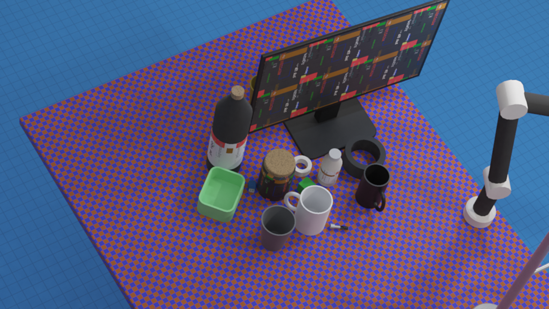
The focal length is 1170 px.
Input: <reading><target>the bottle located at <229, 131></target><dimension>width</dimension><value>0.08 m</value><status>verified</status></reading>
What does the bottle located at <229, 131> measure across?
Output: 0.08 m wide.
